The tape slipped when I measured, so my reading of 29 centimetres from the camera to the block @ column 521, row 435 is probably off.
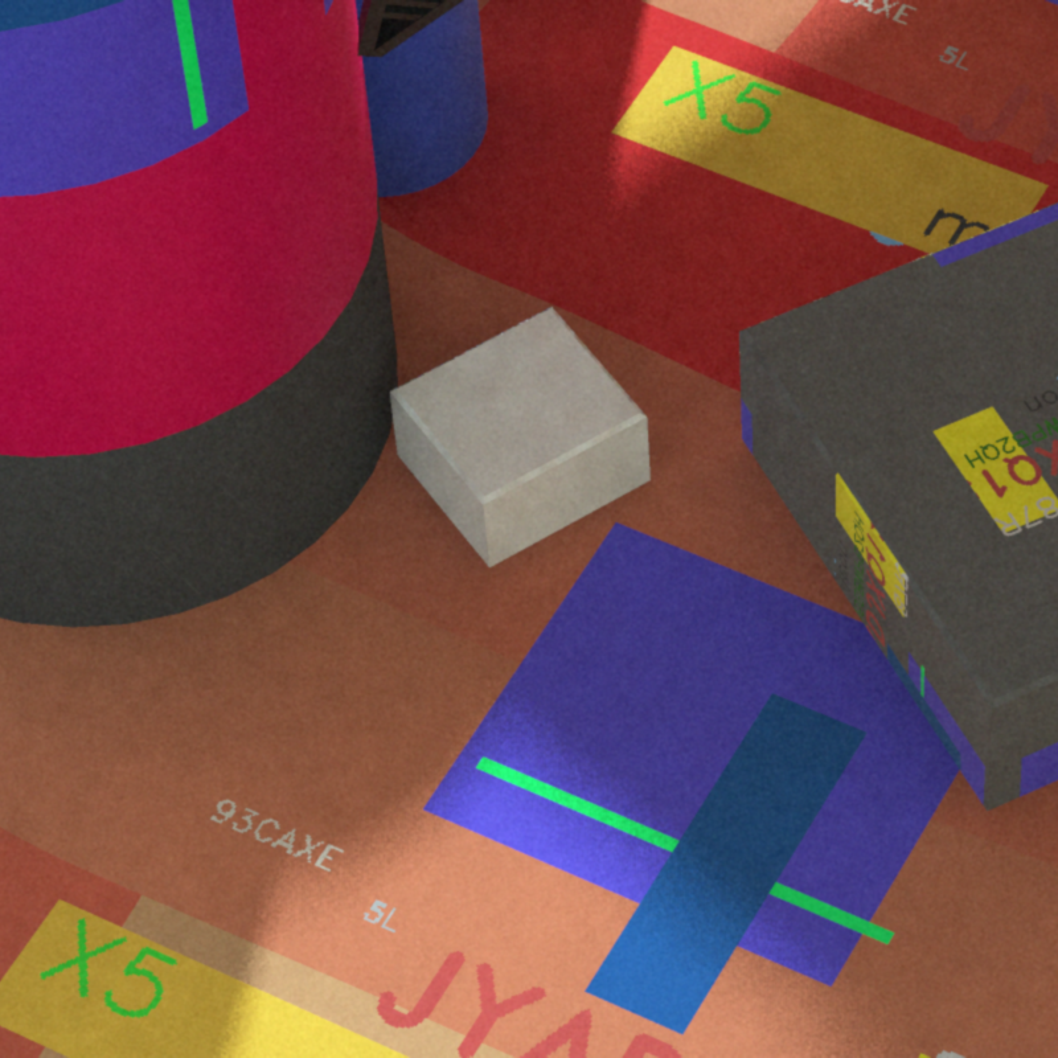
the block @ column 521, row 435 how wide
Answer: approx. 3.2 centimetres
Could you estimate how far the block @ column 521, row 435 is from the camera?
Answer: approx. 66.3 centimetres
